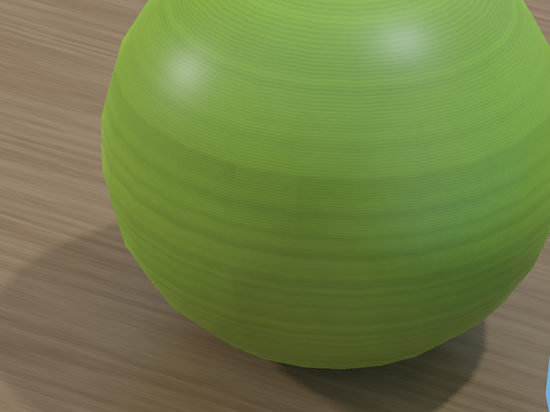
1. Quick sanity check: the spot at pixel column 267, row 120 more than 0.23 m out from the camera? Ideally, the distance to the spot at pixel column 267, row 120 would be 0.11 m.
Yes.
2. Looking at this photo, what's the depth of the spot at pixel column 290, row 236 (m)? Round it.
Depth: 0.42 m.
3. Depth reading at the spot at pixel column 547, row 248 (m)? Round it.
0.5 m from the camera.
